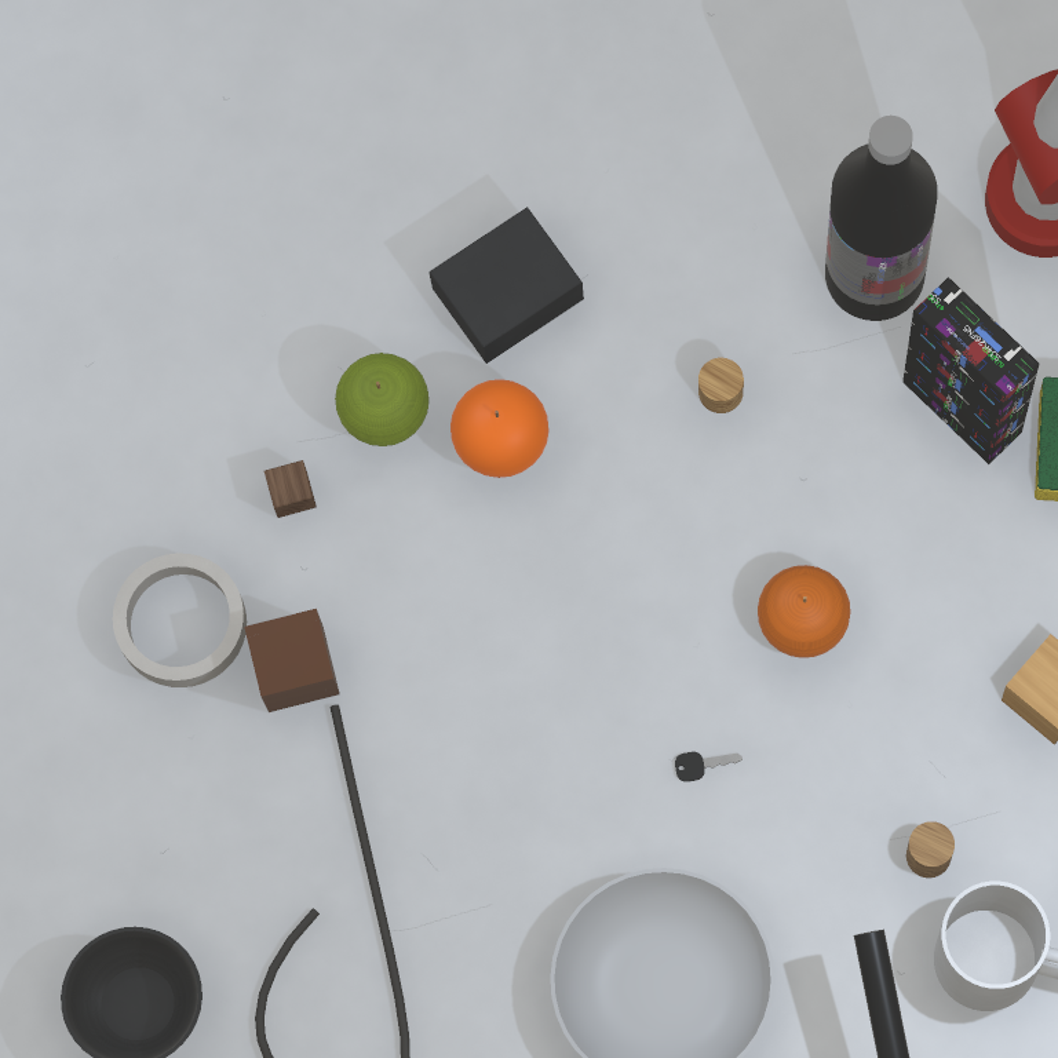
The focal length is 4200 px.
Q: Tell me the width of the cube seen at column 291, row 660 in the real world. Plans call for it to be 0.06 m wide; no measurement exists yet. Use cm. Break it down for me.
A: Distance from the camera ≈ 305.0 cm
Endpoints: (255, 669), (327, 651)
Apparent size = √((327 - 255)² + (669 - 651)²) = 74 px
Real size = distance from the camera · apparent size / focal length = 305.0 · 74 / 4200 = 5.4 cm
